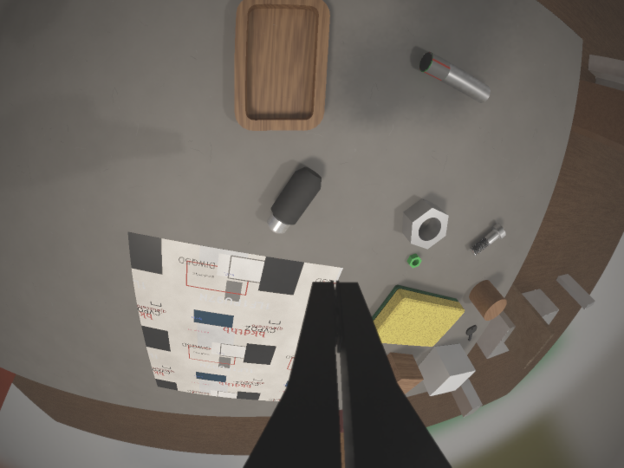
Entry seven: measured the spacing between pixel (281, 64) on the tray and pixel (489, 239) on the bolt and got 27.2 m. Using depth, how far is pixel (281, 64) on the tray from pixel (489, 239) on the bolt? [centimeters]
Roughly 27.2 centimetres. The 27.2 m figure must have the wrong number or unit.
